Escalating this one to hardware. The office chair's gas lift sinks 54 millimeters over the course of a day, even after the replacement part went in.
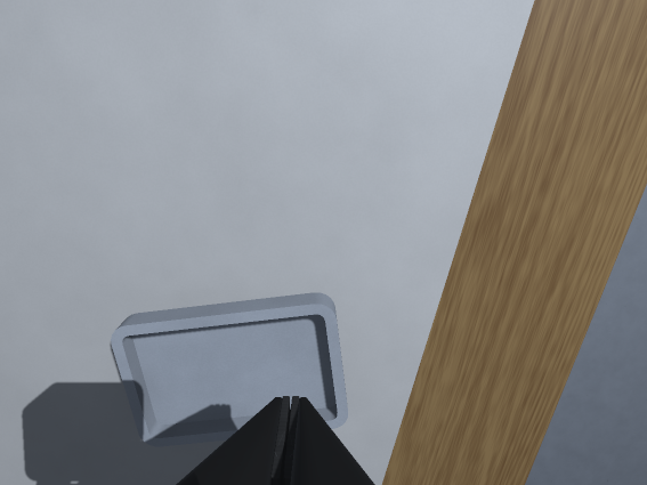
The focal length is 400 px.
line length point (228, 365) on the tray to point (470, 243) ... 133 millimeters
